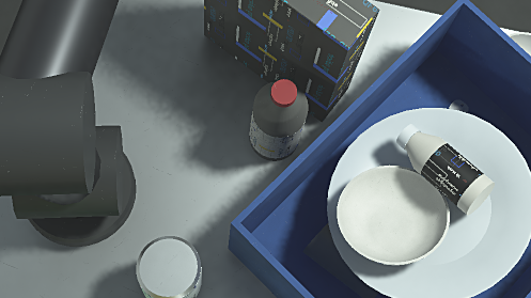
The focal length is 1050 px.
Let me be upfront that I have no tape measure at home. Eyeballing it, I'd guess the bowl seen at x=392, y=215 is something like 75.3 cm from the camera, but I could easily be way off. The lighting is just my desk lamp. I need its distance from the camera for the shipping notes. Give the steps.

Physical size ≈ 12.8 cm
Edge pixels: (352, 180), (433, 252)
Apparent size = √((433 - 352)² + (252 - 180)²) = 108 px
Distance = focal length × physical size / apparent size = 1050 × 12.8 / 108 = 124.4 cm
